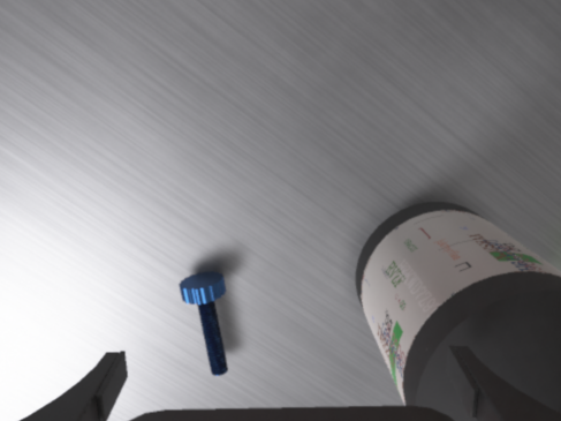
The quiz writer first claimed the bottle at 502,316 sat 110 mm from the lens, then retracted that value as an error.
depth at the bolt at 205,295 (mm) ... 231
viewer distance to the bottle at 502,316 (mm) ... 149
